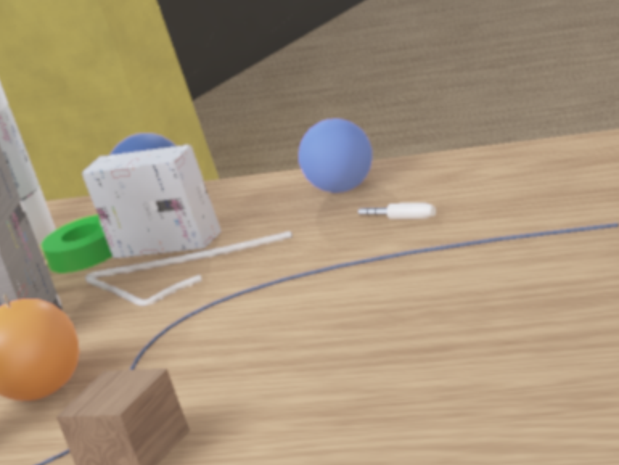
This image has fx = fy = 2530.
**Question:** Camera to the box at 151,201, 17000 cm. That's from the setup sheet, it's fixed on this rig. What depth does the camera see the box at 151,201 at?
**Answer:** I think there's been a mix-up: it looks like 194 cm, not 17000 cm.

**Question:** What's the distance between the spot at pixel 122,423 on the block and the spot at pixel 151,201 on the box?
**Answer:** 38 cm

